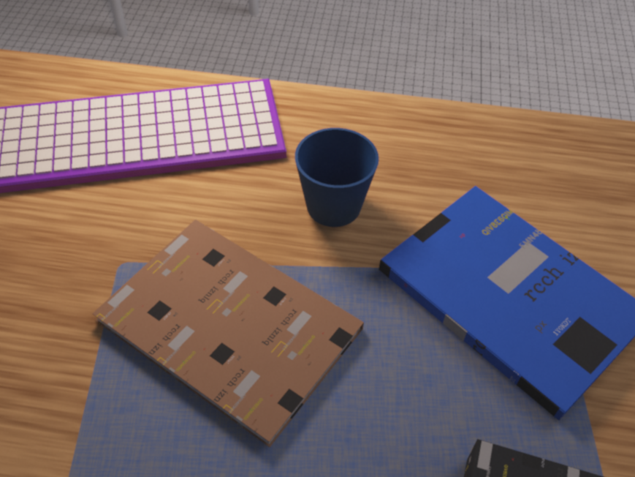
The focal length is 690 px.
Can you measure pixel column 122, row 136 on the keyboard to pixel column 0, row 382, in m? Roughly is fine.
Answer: About 0.31 metres.
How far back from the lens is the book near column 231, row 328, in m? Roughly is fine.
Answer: About 0.64 metres.
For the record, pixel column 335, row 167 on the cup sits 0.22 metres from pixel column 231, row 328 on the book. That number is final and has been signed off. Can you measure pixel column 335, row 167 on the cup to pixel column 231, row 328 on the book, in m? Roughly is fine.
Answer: 0.22 metres.
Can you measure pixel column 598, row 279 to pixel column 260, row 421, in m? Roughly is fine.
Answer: About 0.36 metres.
